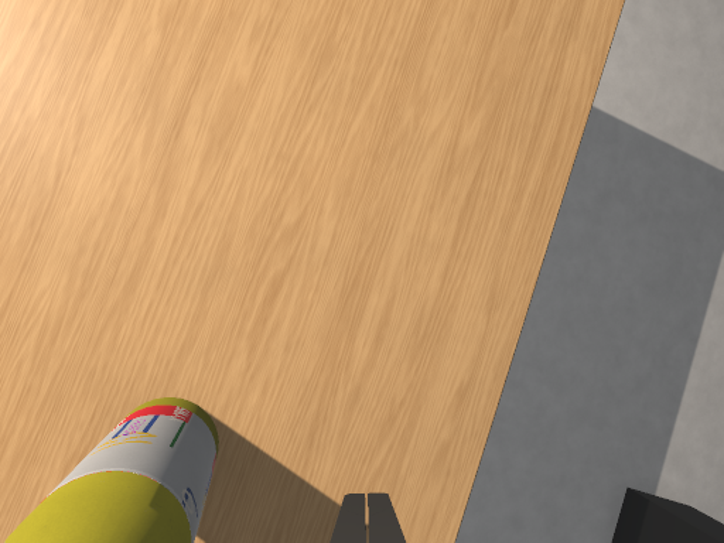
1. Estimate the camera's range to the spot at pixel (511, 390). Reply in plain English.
Measured from the camera, the spot at pixel (511, 390) is 122 cm away.
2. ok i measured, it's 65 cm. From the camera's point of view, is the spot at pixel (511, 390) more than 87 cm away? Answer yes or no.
no
